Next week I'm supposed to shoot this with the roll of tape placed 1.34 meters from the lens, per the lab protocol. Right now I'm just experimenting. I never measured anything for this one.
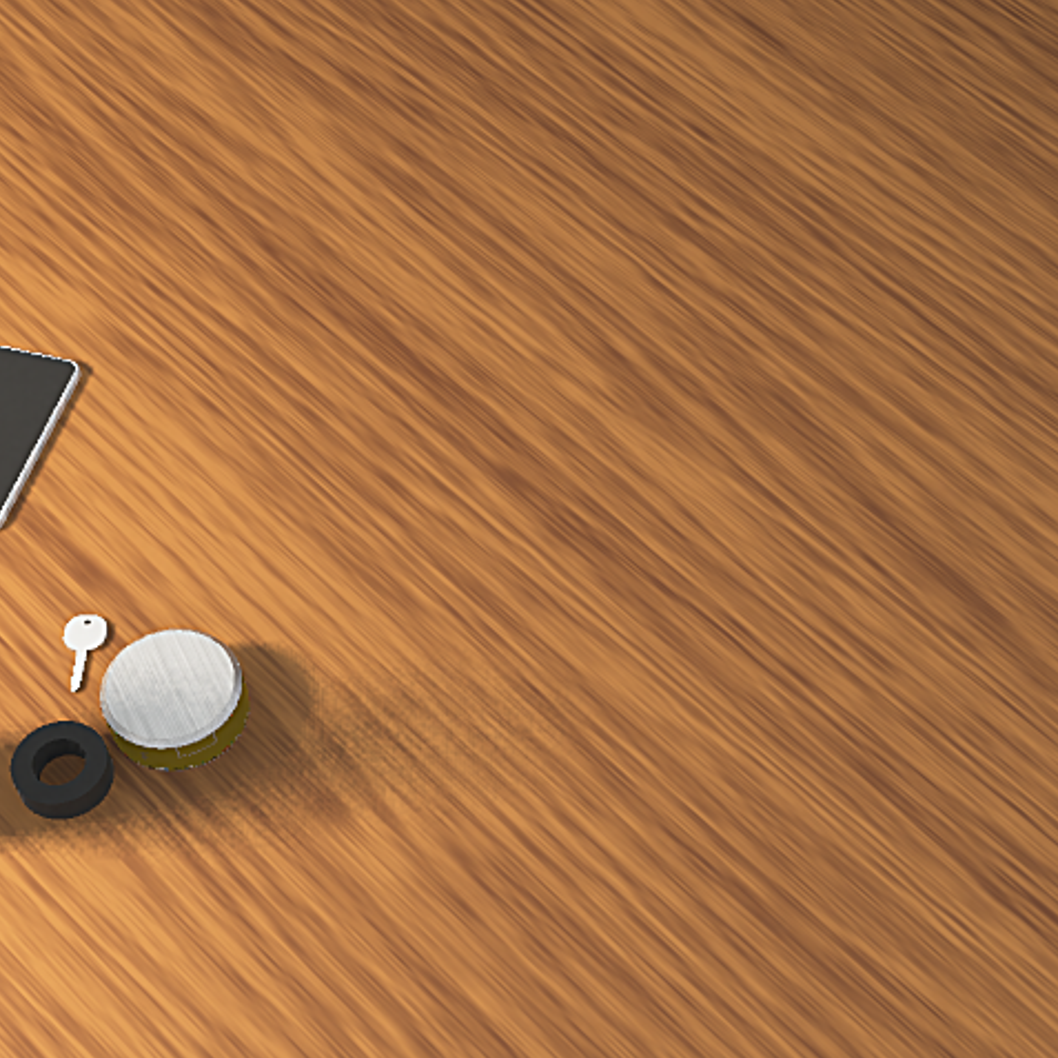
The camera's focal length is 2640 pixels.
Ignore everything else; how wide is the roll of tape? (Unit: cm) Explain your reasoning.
Distance from the camera ≈ 156.7 cm
Edge pixels: (18, 792), (105, 748)
Apparent size = √((105 − 18)² + (792 − 748)²) = 97 px
Real size = distance from the camera × apparent size ÷ focal length = 156.7 × 97 ÷ 2640 = 5.8 cm
